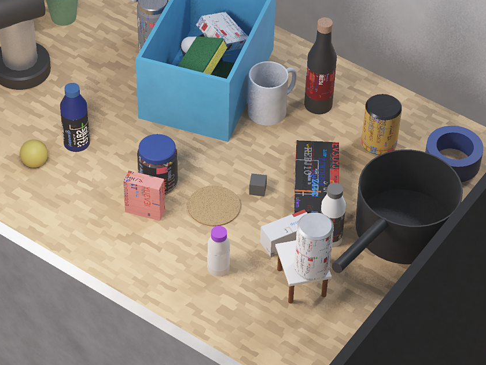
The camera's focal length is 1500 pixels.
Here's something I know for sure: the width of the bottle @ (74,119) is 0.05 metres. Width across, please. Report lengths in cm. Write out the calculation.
Actual span = 5.0 cm (your figure)
Answer: 5.0 cm
